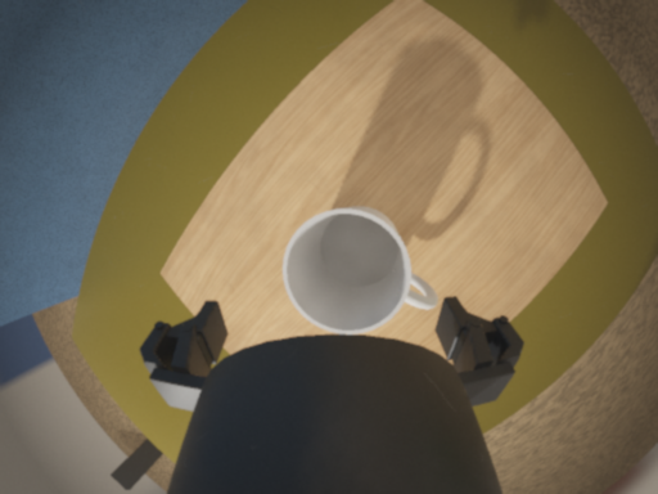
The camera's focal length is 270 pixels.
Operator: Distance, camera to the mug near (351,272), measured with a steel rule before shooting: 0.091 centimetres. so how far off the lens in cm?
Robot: I think there's been a mix-up: it looks like 28.6 centimetres, not 0.091 centimetres.
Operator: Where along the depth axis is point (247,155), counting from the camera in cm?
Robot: About 29.1 centimetres.
